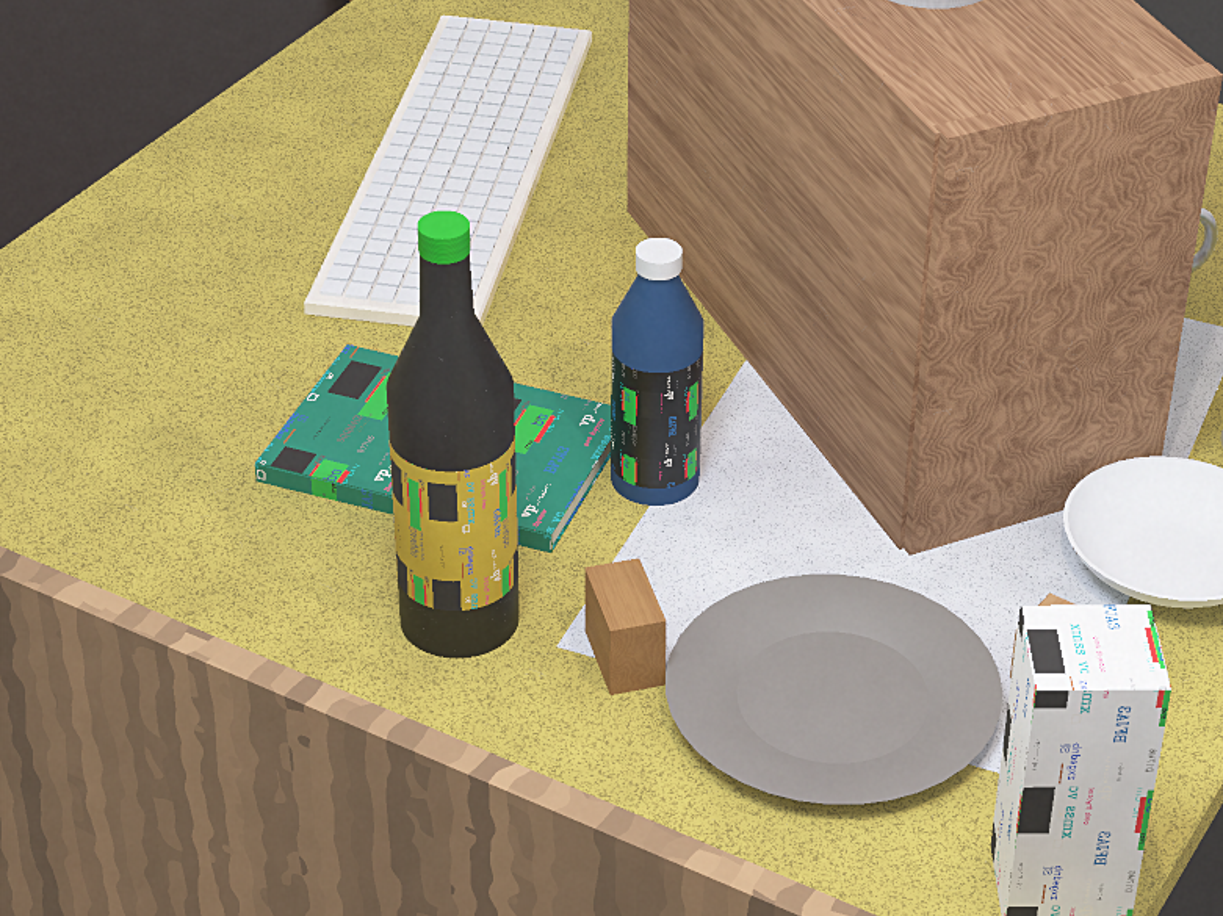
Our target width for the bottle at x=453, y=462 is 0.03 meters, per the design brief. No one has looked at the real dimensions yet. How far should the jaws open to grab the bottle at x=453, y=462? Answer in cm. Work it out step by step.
Depth ≈ 165.8 cm
Endpoints: (389, 437), (514, 431)
Size in the image = √((514 − 389)² + (437 − 431)²) = 125 px
Focal length ≈ 2770 px
Real size = depth × size in the image / focal length = 165.8 × 125 / 2770 = 7.5 cm
